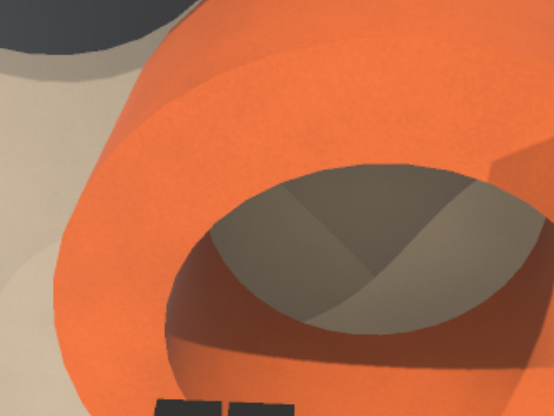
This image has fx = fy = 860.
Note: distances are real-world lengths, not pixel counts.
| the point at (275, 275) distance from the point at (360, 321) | 25 mm |
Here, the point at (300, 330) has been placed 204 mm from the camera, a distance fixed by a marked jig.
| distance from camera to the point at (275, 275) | 200 mm |
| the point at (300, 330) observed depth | 204 mm |
